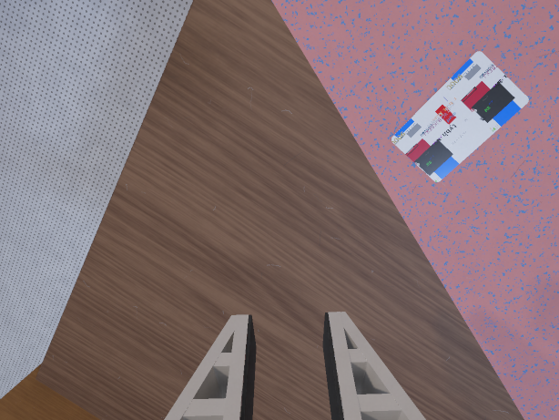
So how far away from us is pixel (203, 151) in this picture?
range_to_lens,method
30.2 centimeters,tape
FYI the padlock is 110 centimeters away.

30.2 centimeters

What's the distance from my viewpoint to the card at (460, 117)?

about 25.4 centimeters

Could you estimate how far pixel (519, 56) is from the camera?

about 23.6 centimeters

